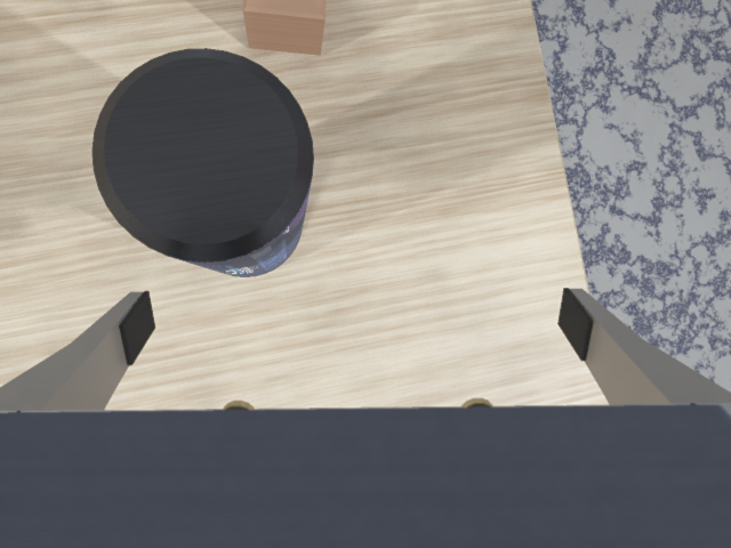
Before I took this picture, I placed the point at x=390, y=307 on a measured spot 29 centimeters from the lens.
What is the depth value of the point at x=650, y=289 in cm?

108.9 centimeters

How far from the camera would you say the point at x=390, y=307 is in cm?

29 centimeters

